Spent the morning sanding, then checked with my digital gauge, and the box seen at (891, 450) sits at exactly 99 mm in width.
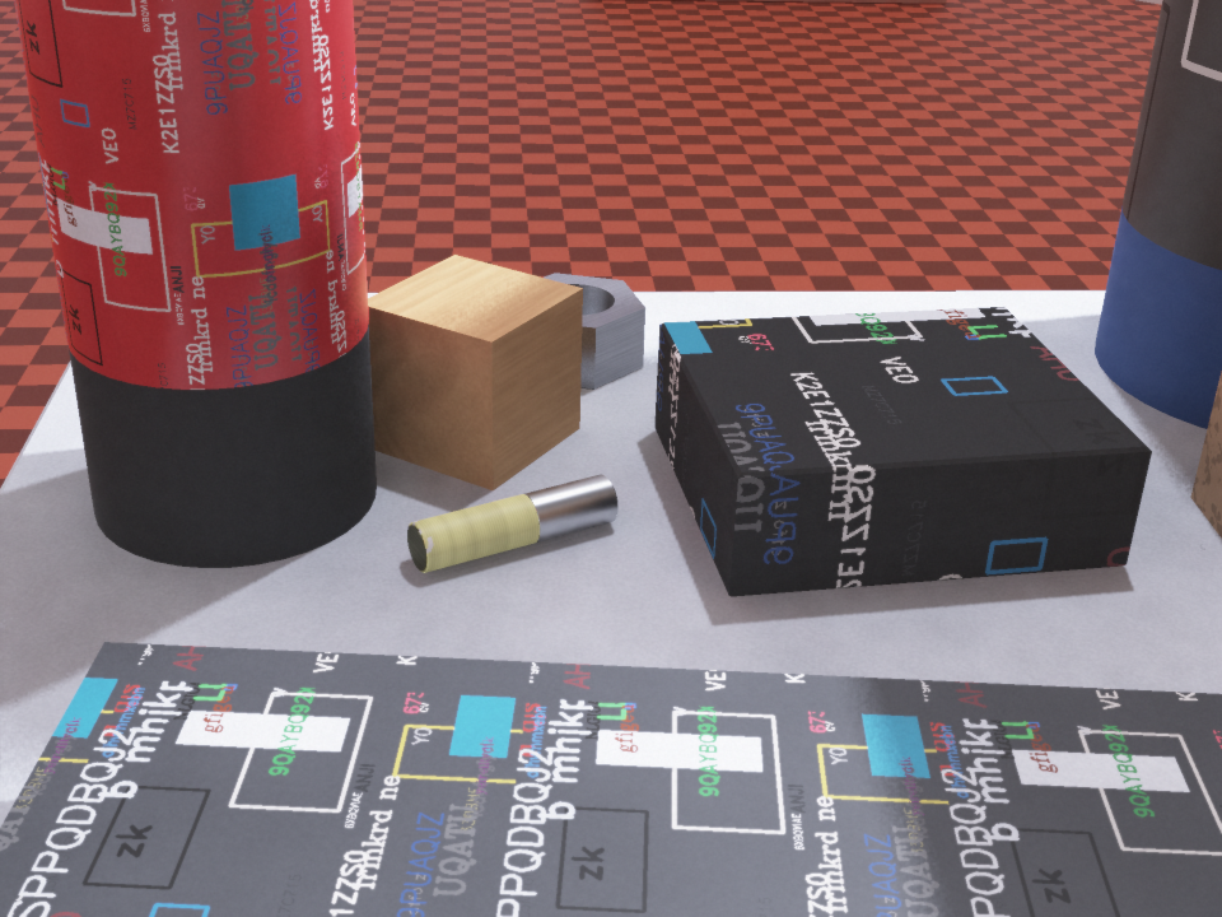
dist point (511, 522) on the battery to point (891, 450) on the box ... 77 mm
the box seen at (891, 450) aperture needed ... 99 mm
